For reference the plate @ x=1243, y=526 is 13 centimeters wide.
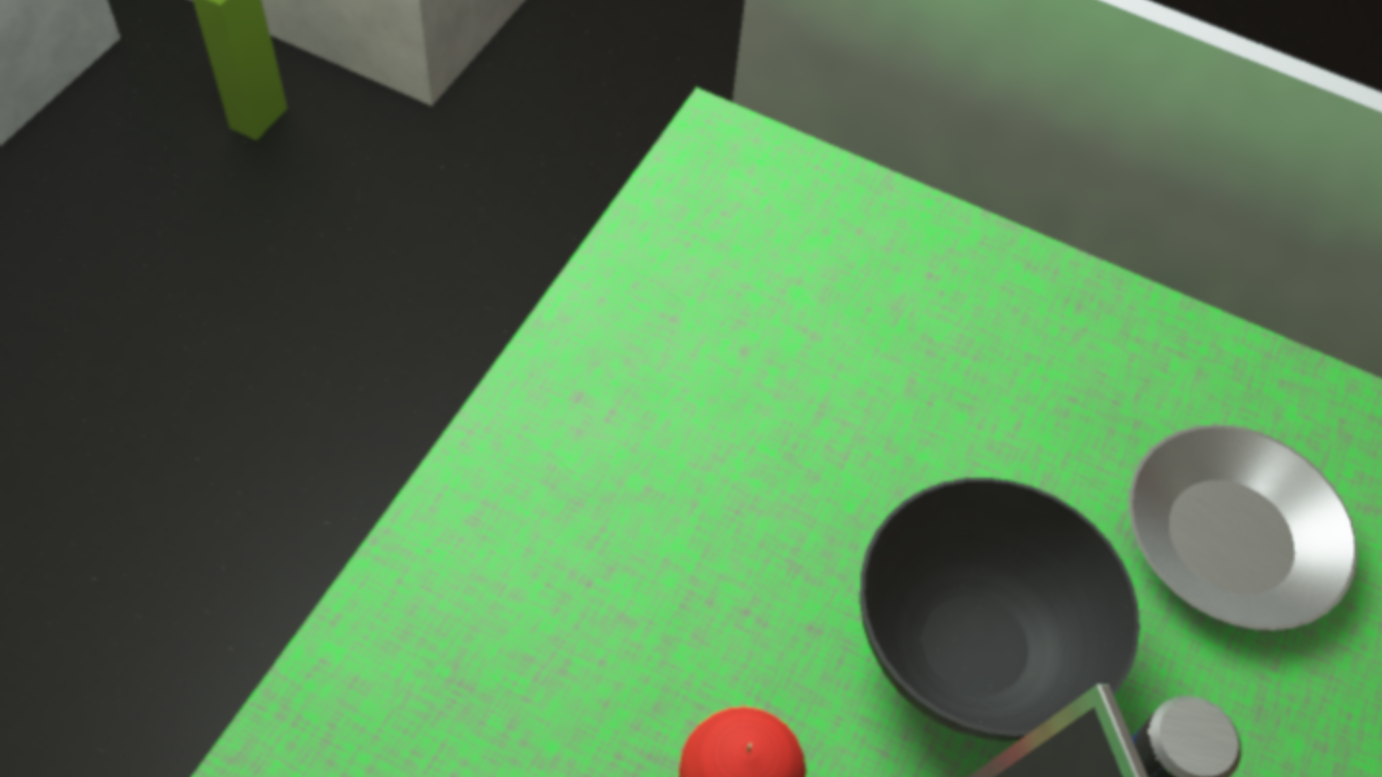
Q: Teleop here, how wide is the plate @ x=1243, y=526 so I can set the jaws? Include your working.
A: Physical size = 13.0 cm (from the question)
No estimate is needed, so the answer is 13.0 cm.
